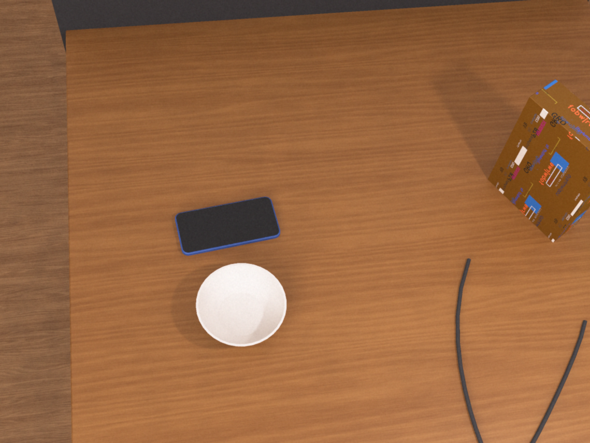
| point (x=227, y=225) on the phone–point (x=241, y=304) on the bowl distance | 0.136 m |
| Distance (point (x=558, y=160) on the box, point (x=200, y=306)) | 0.571 m |
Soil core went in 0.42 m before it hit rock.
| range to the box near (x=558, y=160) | 1.161 m |
